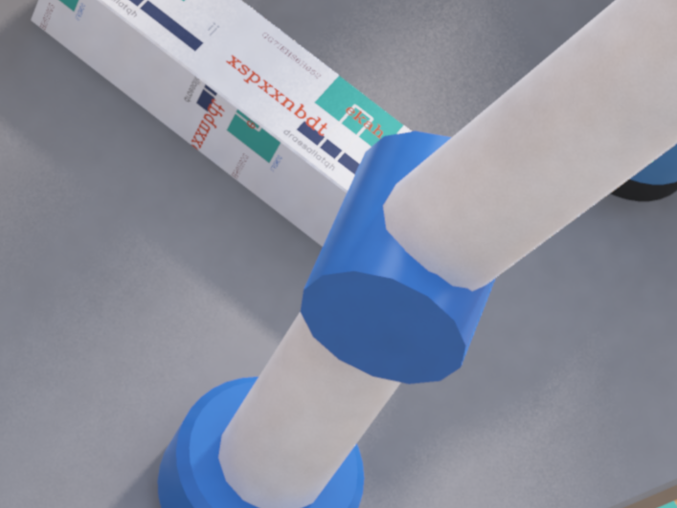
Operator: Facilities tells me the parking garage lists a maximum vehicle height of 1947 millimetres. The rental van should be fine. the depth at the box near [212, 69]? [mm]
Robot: 1074
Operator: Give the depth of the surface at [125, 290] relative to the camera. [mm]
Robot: 1059
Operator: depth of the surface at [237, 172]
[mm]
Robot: 1097
